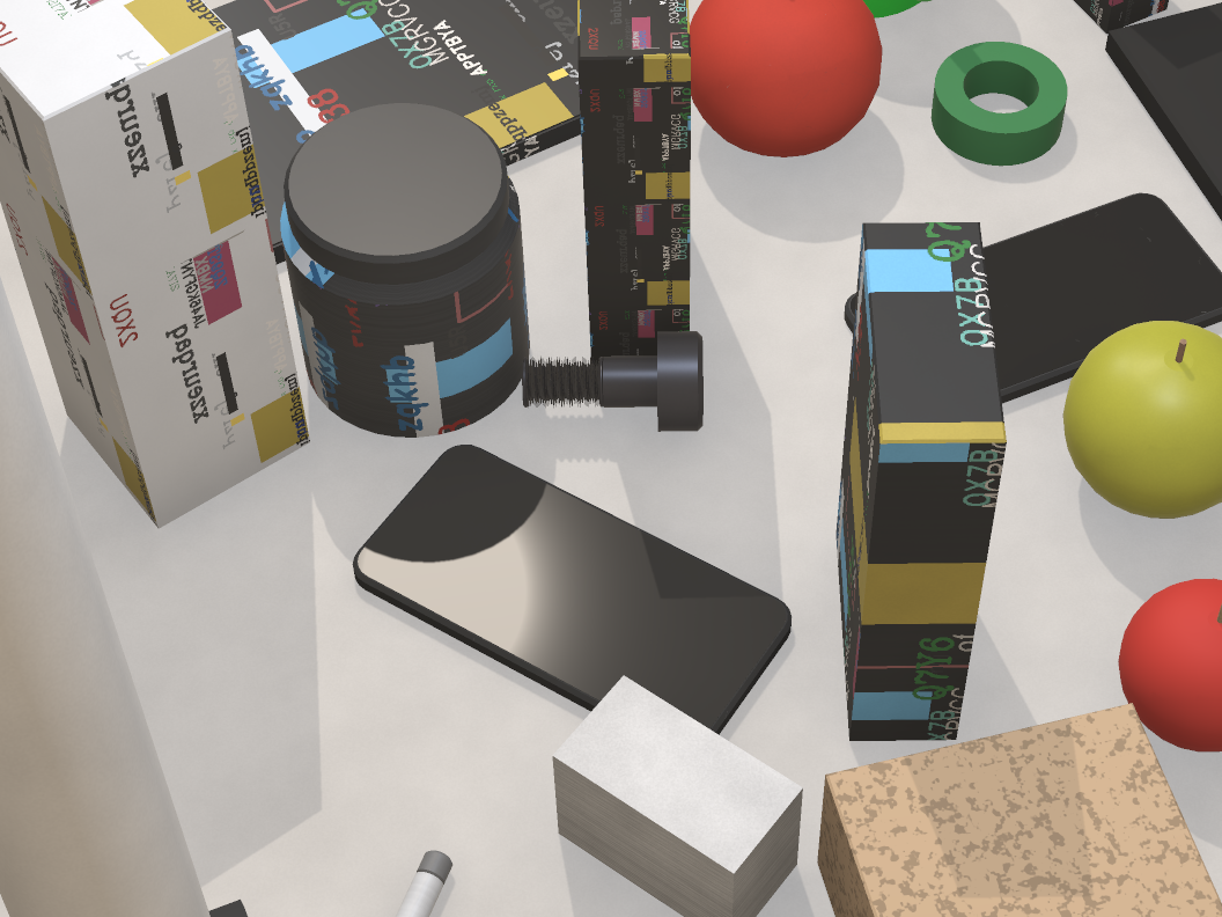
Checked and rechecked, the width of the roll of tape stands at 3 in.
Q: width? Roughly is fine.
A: 3 in
